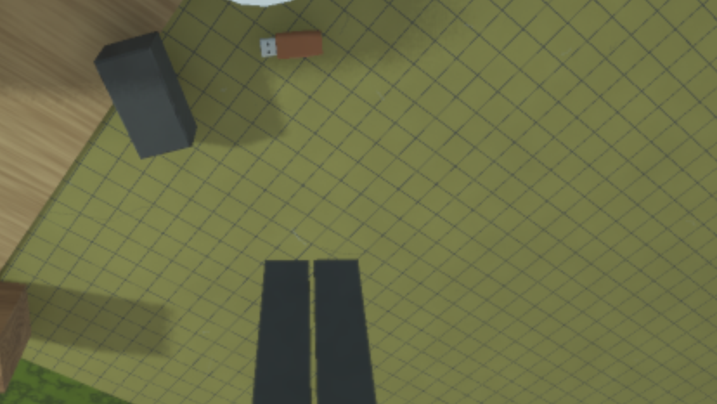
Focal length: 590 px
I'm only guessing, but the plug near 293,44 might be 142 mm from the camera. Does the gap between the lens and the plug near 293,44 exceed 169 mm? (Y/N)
Y

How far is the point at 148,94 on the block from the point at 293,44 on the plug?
66 mm

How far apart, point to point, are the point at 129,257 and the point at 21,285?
63 mm

